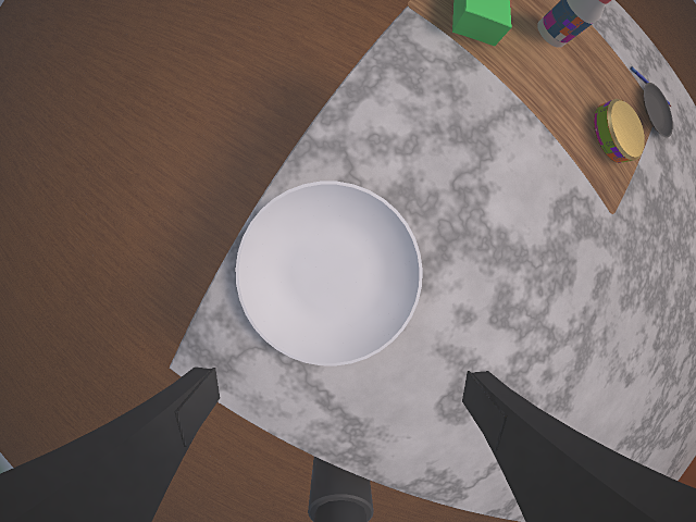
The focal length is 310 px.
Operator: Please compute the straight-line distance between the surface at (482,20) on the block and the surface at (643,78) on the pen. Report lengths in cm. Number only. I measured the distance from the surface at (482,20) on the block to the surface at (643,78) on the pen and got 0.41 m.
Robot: 41
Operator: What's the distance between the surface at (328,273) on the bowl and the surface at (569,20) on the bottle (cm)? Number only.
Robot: 50
